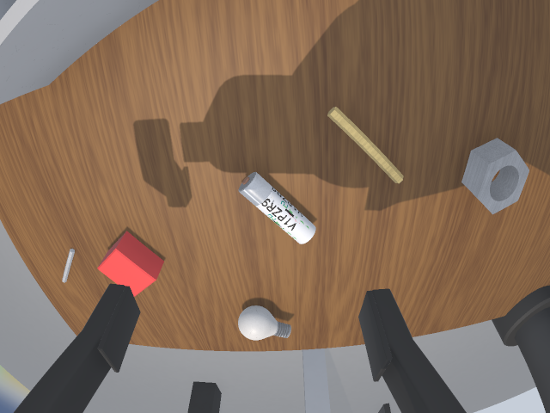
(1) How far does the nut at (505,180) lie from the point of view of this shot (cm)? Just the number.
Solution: 15.6
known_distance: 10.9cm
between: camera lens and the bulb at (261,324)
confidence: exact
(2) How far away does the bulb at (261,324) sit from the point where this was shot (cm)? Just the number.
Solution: 10.9
